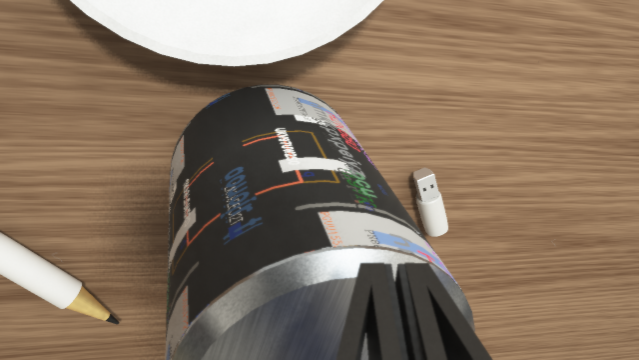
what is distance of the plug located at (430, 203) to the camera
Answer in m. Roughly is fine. 0.23 m
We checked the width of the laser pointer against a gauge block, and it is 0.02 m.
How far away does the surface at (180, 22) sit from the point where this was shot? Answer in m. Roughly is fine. 0.16 m
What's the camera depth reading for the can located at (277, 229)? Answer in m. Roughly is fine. 0.11 m
